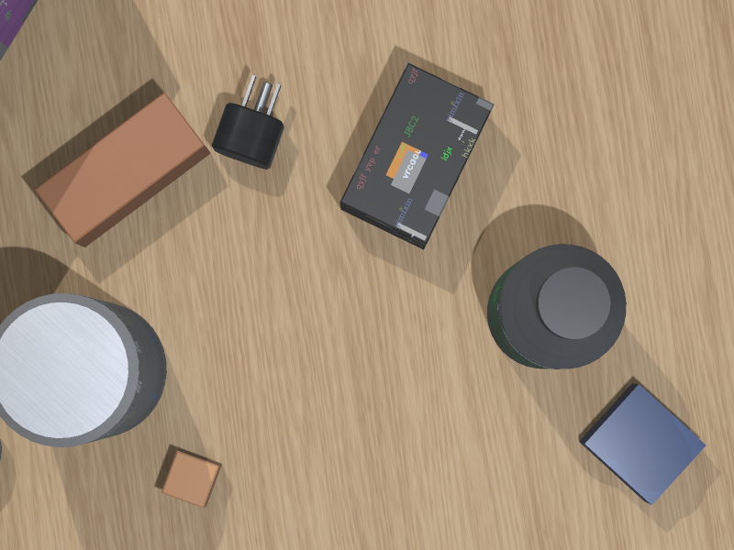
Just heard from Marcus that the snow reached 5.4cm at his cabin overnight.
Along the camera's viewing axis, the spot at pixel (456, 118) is 90cm out.
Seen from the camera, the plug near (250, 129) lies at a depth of 91cm.
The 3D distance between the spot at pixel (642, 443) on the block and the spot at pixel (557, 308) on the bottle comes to 14cm.
